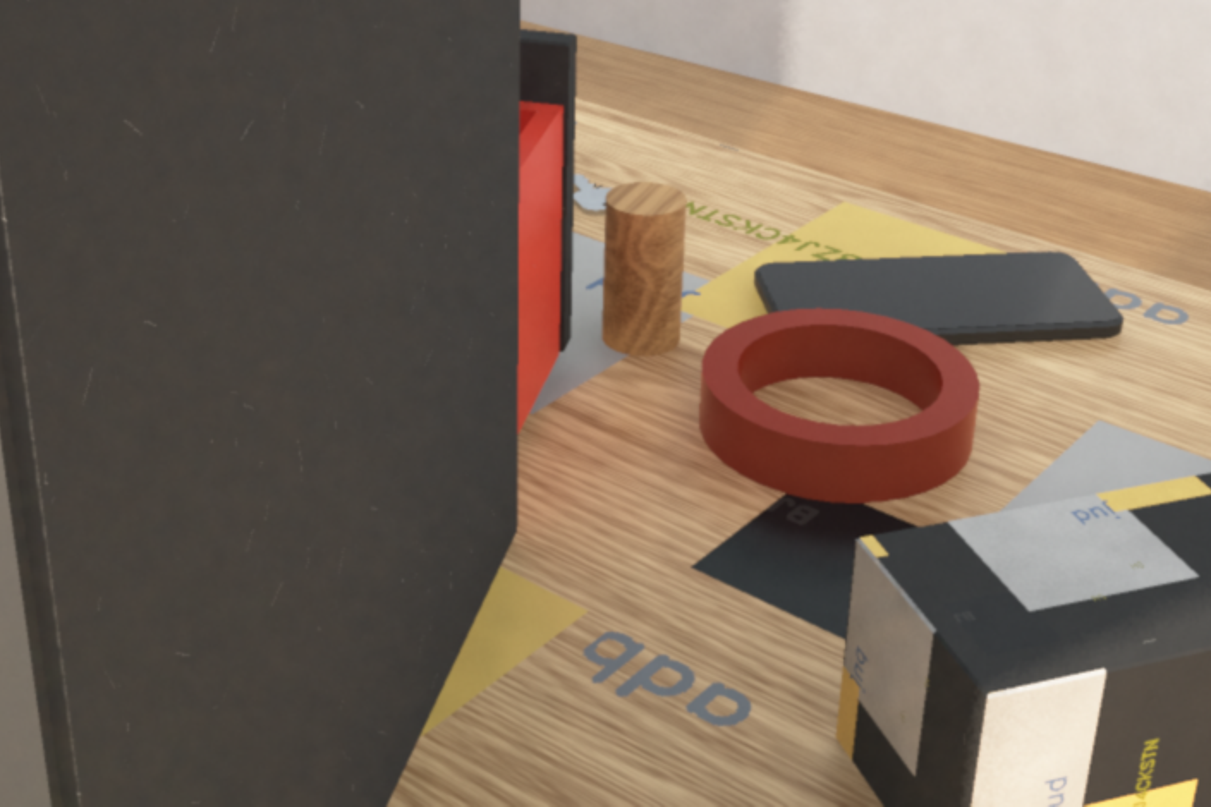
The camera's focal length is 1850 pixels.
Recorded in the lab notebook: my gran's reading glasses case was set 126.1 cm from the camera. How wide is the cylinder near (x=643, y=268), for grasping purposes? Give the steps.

Distance from the camera ≈ 73.9 cm
Edges: (603, 267), (682, 269)
Size in the image = √((682 − 603)² + (269 − 267)²) = 79 px
Real size = distance from the camera × size in the image ÷ focal length = 73.9 × 79 ÷ 1850 = 3.2 cm
